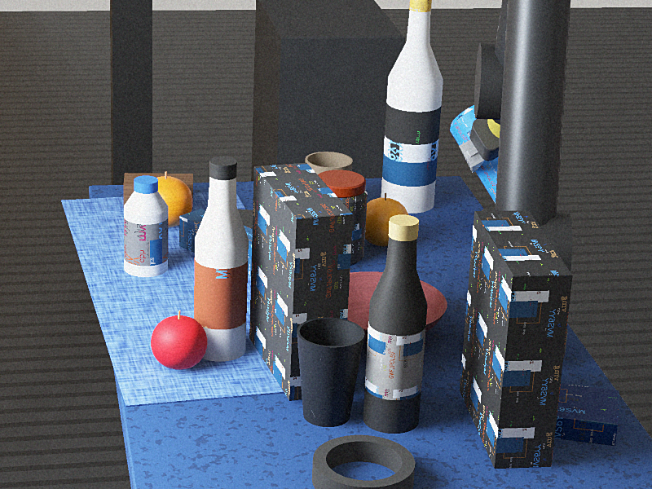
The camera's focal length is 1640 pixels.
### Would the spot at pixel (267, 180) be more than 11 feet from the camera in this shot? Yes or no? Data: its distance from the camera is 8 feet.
no

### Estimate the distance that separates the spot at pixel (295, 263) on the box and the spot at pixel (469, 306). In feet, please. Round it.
1 foot

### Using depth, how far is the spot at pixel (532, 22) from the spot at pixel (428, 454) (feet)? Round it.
2 feet

